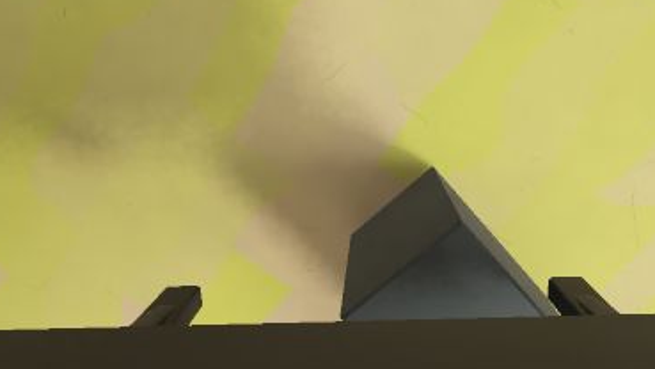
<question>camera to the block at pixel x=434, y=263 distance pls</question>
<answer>14.1 centimeters</answer>
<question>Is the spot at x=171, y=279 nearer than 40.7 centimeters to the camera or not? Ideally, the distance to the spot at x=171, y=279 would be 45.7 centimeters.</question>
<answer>yep</answer>
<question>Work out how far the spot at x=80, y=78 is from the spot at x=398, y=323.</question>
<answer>19.3 centimeters</answer>
